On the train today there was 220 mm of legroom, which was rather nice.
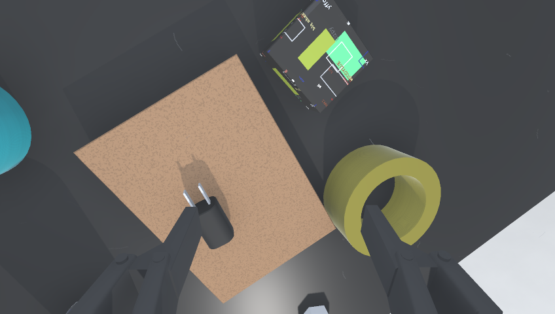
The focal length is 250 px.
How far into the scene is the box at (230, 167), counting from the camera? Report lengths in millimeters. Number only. 216
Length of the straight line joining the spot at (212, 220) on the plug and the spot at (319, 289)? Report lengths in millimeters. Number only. 207
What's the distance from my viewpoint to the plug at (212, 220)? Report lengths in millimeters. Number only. 200
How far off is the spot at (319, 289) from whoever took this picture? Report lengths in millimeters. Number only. 328
